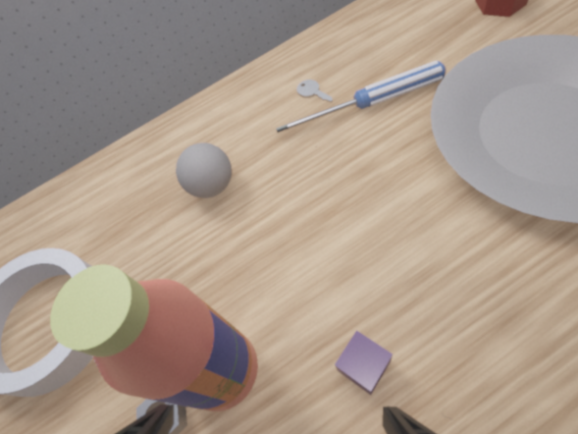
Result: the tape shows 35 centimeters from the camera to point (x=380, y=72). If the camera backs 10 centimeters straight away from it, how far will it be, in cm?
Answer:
45
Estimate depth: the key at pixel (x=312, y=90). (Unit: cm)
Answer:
34.9
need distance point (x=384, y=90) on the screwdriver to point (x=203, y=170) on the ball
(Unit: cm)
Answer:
15.5
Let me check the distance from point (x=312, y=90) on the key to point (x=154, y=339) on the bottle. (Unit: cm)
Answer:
26.2
